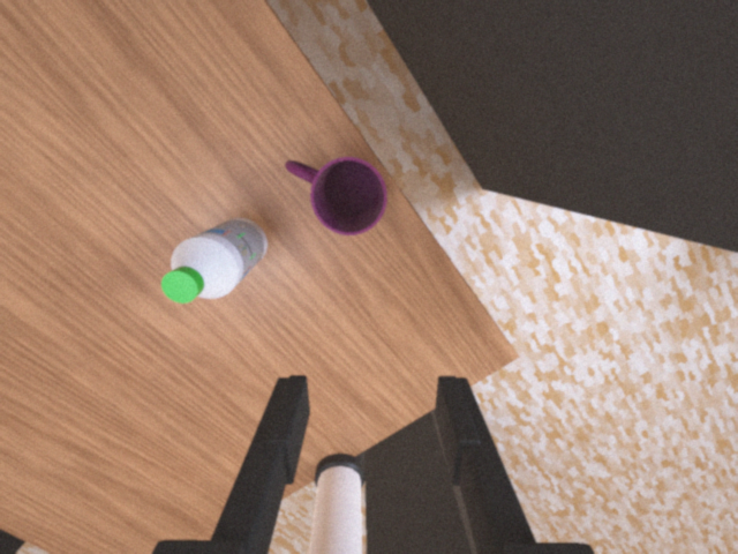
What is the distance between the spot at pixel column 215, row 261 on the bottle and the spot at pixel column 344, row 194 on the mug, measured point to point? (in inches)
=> 6.9
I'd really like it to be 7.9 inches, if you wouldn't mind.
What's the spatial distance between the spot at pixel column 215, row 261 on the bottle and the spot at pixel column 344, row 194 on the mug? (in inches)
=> 6.9
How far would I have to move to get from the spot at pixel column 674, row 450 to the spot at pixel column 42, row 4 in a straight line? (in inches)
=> 115
